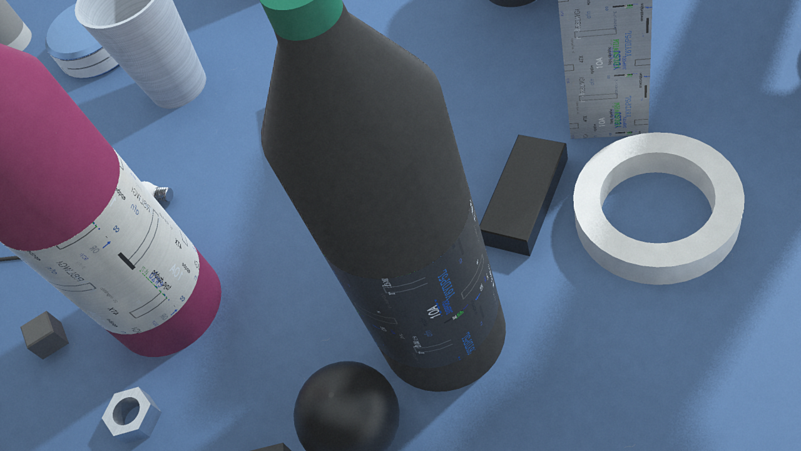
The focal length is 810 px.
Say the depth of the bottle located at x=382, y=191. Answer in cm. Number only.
35.8
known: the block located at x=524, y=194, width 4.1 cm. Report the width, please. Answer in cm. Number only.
4.1
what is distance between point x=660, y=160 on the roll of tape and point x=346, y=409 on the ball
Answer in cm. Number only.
28.8
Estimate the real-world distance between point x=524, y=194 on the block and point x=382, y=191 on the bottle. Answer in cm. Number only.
25
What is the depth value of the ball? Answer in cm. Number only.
48.2
